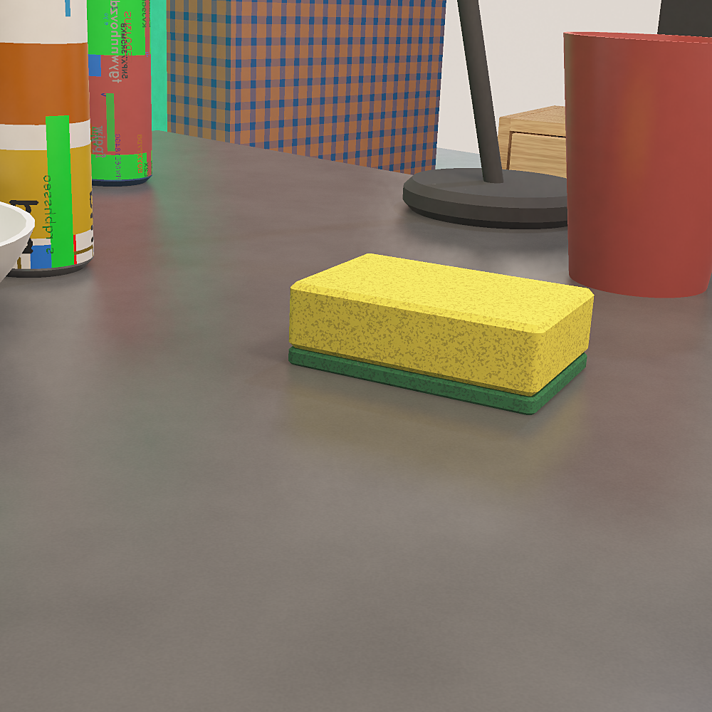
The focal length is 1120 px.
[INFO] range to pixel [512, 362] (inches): 13.8
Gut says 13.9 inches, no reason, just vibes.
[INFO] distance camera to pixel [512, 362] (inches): 13.8
